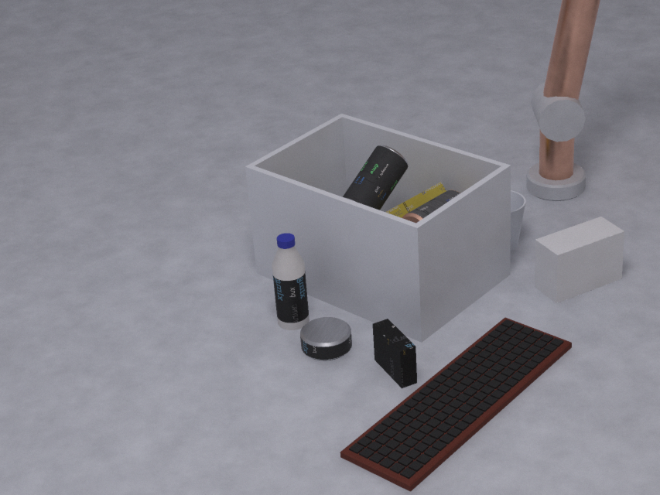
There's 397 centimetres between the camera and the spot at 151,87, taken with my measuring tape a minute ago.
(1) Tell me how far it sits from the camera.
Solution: 397 centimetres.
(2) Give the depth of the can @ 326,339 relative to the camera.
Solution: Approximately 270 centimetres.
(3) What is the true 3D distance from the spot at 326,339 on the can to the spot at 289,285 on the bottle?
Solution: Approximately 14 centimetres.
